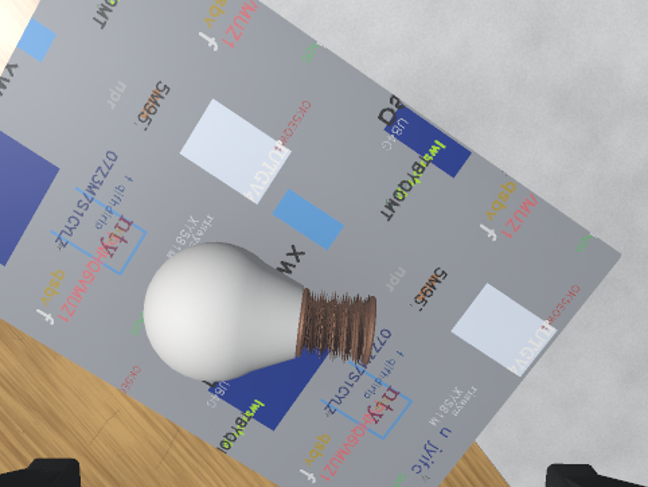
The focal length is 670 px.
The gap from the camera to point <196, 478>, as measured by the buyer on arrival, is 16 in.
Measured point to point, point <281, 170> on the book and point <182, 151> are 2 in apart.
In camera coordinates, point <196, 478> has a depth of 16 in.
